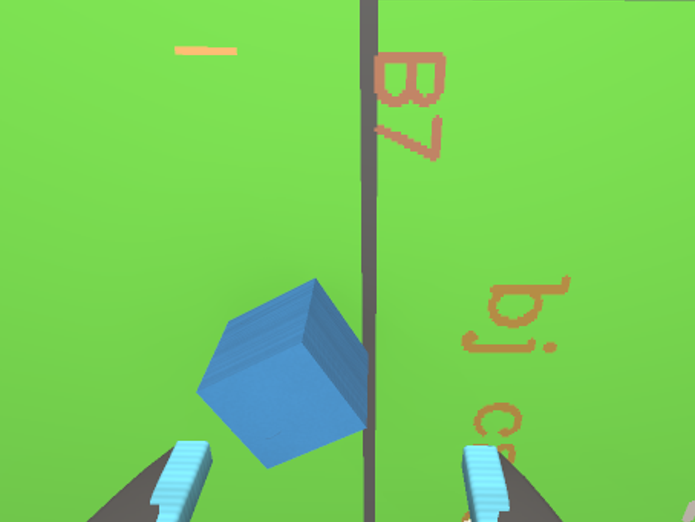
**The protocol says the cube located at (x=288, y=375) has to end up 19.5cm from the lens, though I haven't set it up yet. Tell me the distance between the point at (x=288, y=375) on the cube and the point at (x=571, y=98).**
roughly 8.5cm

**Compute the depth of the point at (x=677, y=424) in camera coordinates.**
roughly 14.6cm

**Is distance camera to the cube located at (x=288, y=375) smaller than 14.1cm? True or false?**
true

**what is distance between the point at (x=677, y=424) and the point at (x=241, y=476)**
roughly 13.4cm

